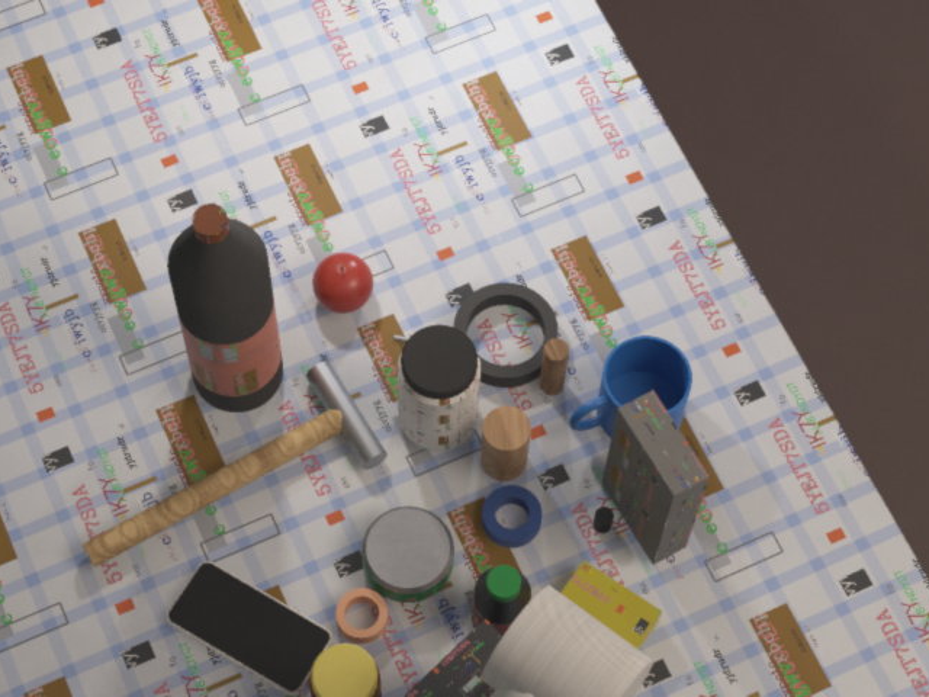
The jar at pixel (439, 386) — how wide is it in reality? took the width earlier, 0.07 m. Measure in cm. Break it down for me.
Actual size ≈ 7.0 cm (as stated)
There's nothing to calculate: the width is 7.0 cm.
